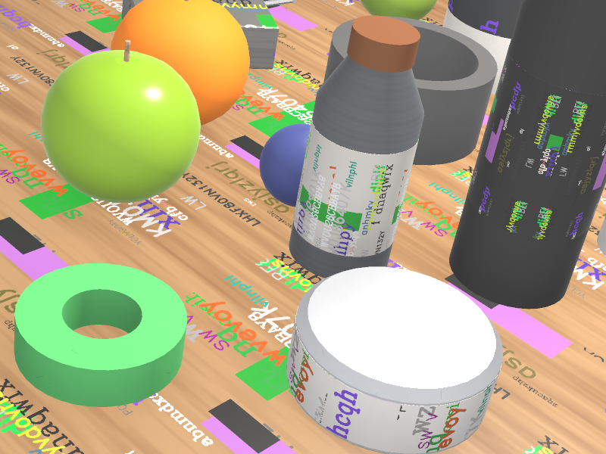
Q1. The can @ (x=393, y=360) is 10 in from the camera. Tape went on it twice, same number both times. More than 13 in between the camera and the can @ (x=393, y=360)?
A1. No

